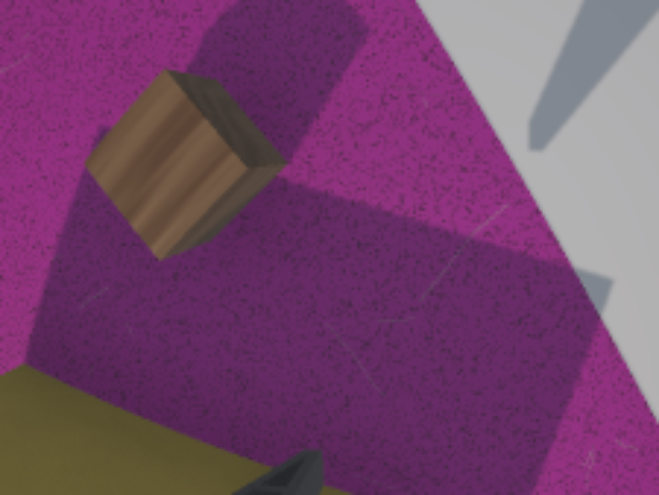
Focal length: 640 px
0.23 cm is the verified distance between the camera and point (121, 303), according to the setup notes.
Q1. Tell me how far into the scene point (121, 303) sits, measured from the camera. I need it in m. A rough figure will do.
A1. About 0.23 m, going by the photo. Is 0.23 cm a typo?

